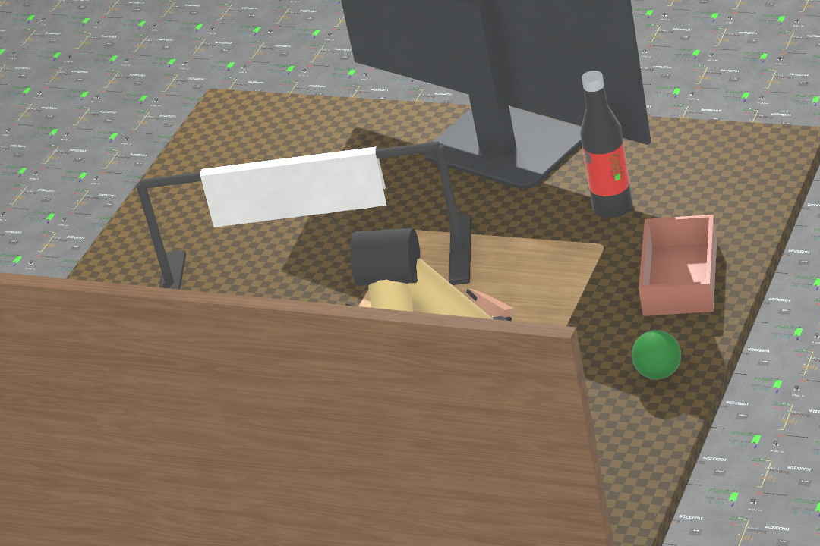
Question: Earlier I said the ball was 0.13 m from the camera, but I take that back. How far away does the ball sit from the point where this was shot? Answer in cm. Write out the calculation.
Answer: Physical span: about 6.5 cm
Edges: (639, 337), (673, 371)
Span in the image = sqrt((673 - 639)^2 + (371 - 337)^2) = 48 px
Focal length: about 2520 px
Distance = focal length * physical span / span in the image = 2520 * 6.5 / 48 = 341.2 cm
